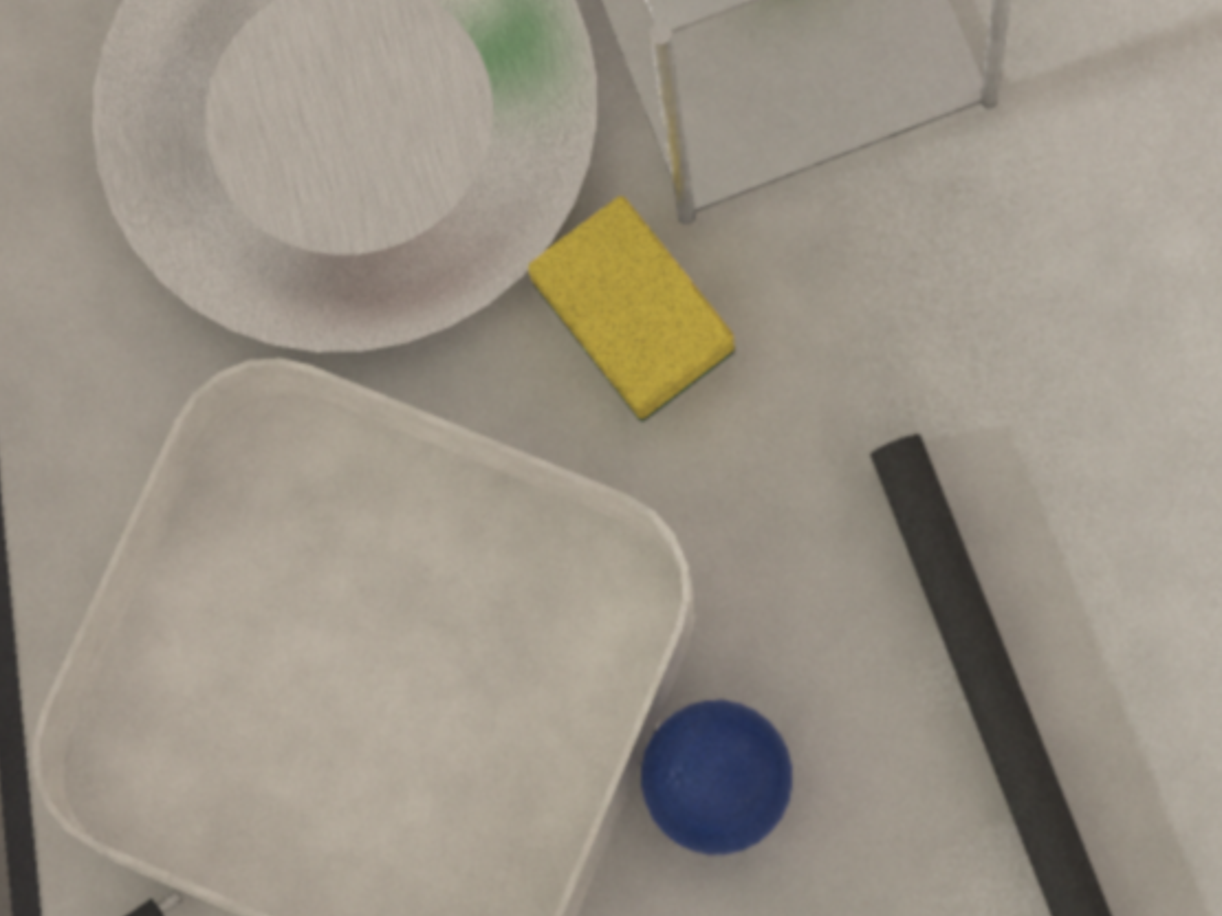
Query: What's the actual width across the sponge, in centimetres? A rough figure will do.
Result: 6 centimetres.
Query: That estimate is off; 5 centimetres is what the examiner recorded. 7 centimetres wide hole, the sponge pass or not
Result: Yes.
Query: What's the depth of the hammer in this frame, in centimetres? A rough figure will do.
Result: 159 centimetres.
